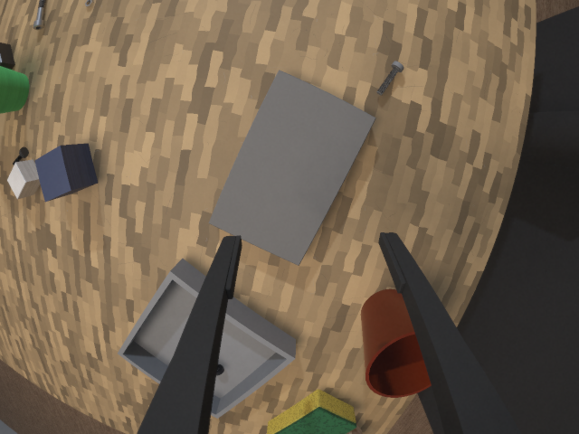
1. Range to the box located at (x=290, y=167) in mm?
Roughly 240 millimetres.
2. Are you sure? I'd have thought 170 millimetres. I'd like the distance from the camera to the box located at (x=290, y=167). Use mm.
Roughly 240 millimetres.
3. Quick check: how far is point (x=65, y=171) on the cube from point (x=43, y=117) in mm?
Roughly 118 millimetres.
